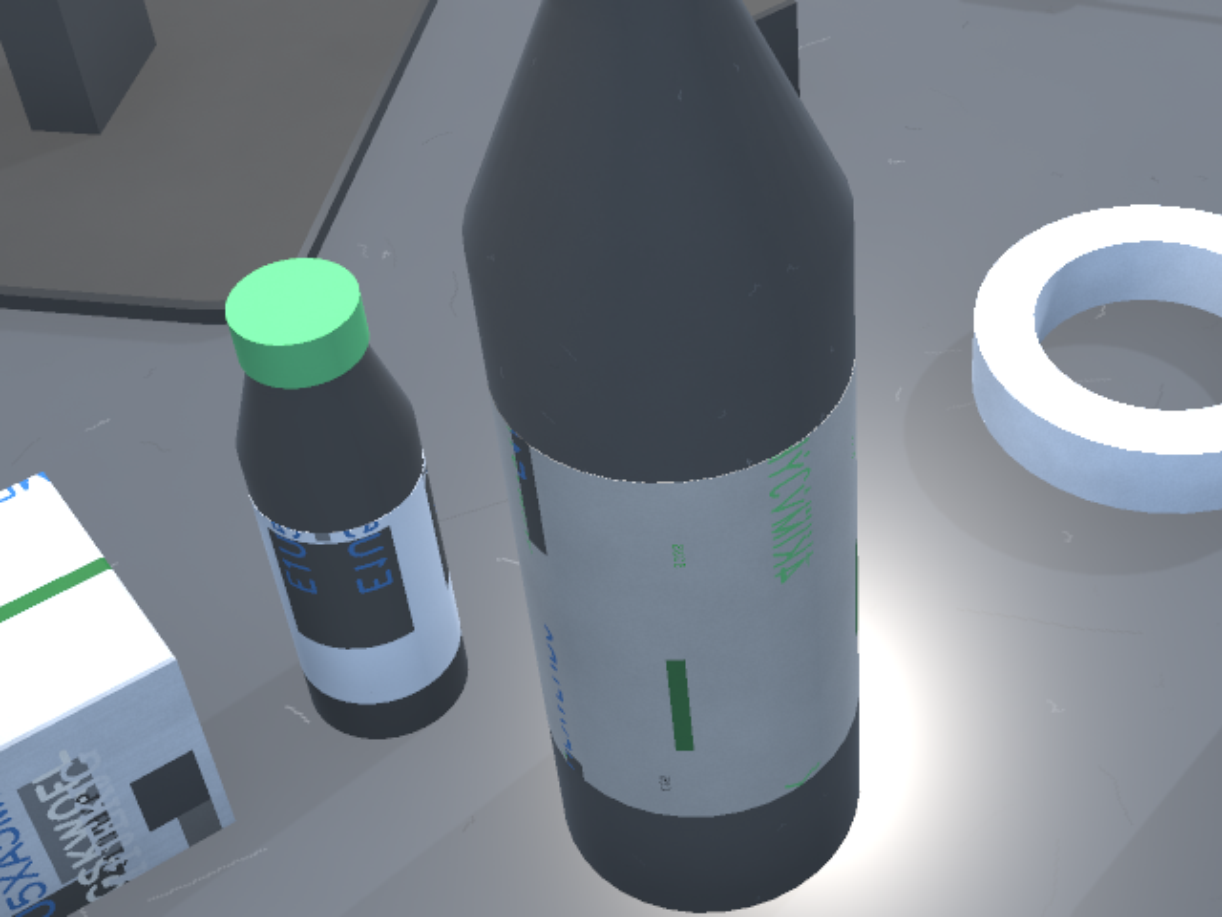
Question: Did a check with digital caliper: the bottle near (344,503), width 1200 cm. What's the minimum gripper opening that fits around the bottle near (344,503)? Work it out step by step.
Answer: 1200 cm can't be right, so I'll go by the picture.
Depth ≈ 50.6 cm
Opposite edges: (258, 519), (428, 476)
Size in the image = sqrt((428 - 258)^2 + (519 - 476)^2) = 175 px
Focal length ≈ 2110 px
True size = depth * size in the image / focal length = 50.6 * 175 / 2110 = 4.2 cm
